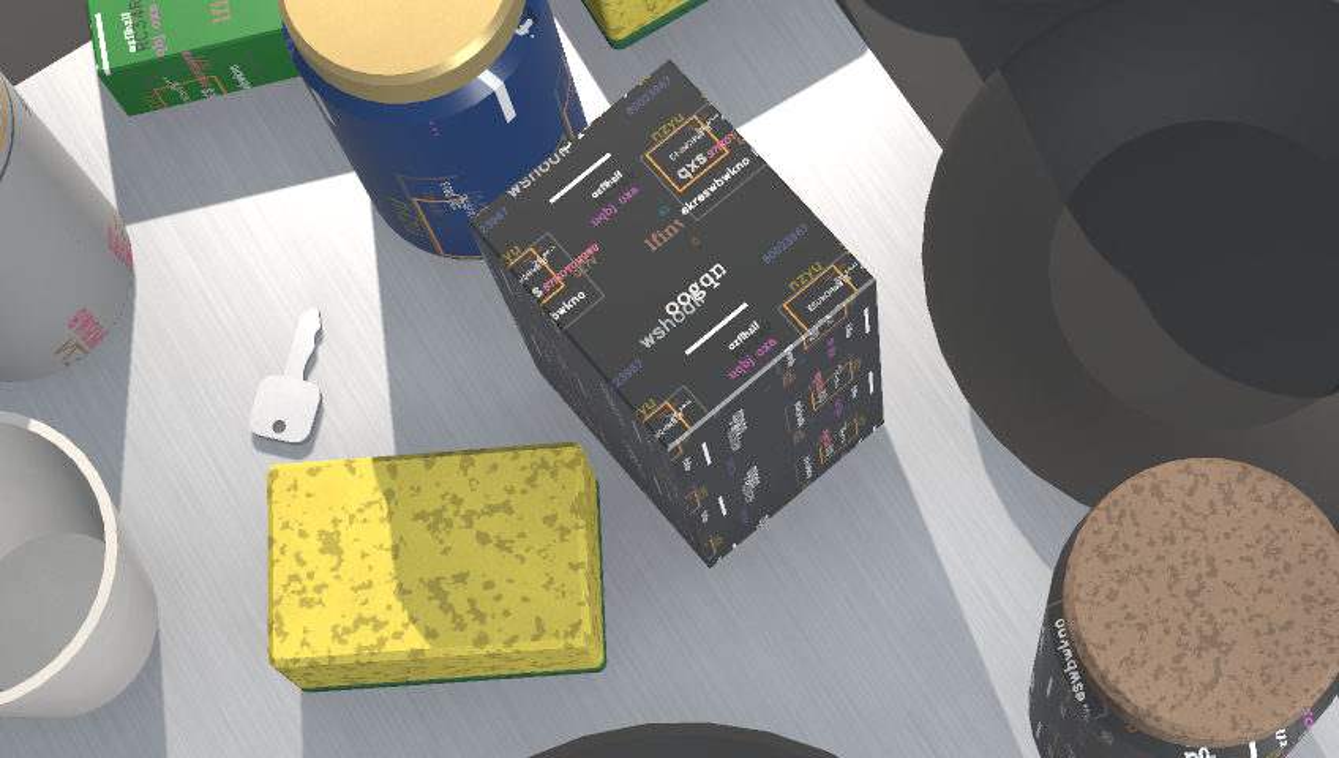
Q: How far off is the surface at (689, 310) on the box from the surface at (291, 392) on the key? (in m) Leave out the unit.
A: 0.174
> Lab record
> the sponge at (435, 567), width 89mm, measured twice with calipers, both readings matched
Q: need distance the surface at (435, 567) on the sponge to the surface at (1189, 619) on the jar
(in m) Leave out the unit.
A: 0.216
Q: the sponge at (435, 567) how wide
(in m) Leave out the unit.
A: 0.089
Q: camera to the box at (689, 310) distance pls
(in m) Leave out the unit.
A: 0.606
